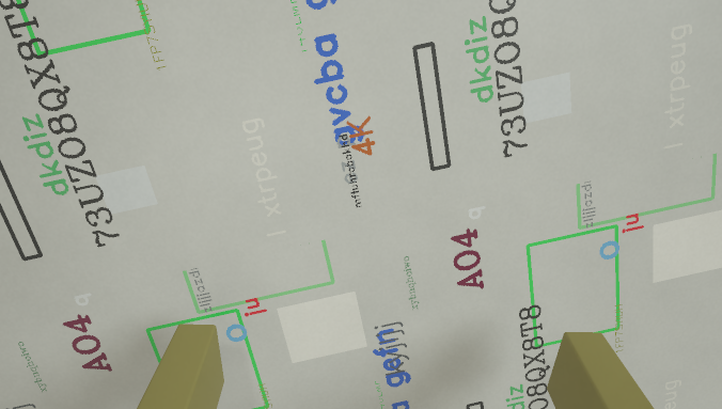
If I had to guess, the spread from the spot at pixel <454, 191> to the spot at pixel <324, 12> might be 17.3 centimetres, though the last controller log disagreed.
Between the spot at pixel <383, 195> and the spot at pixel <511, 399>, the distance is 6.9 centimetres.
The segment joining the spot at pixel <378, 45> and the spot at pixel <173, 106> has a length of 4.4 centimetres.
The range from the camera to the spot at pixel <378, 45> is 10 centimetres.
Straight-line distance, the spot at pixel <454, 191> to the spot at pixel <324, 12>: 4.8 centimetres.
